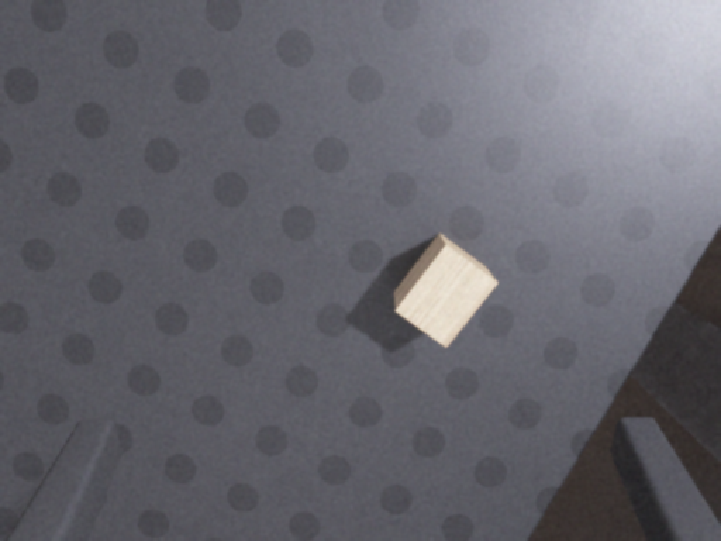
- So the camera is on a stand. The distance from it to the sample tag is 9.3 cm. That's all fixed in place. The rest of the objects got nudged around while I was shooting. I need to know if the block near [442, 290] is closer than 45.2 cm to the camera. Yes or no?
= yes
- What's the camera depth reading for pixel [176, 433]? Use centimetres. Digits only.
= 38.9
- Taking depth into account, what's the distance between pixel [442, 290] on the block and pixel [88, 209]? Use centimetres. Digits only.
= 19.4
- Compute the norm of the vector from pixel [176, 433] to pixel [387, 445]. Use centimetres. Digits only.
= 12.1
